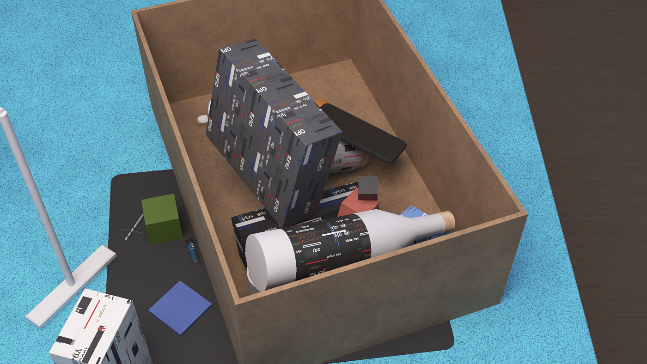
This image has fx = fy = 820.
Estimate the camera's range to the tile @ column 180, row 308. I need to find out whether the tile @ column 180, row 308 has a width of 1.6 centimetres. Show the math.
Real size ≈ 6.7 cm
Edge pixels: (164, 323), (195, 292)
Size in the image = √((195 − 164)² + (323 − 292)²) = 44 px
Distance = focal length × real size / size in the image = 820 × 6.7 / 44 = 124.9 cm
